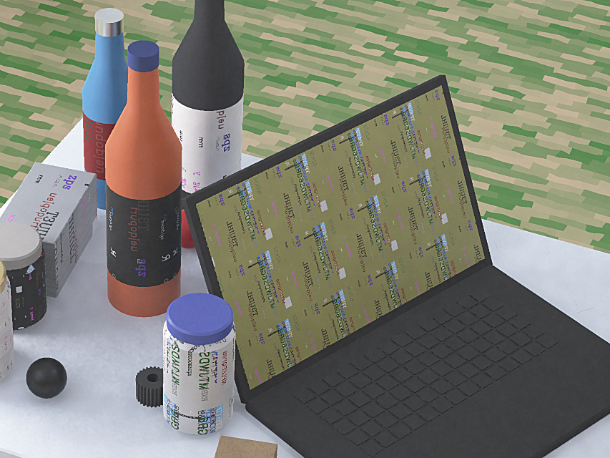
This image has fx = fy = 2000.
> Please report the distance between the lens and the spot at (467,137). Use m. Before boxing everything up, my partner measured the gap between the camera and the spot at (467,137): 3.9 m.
3.9 m.
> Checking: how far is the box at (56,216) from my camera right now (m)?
2.07 m.
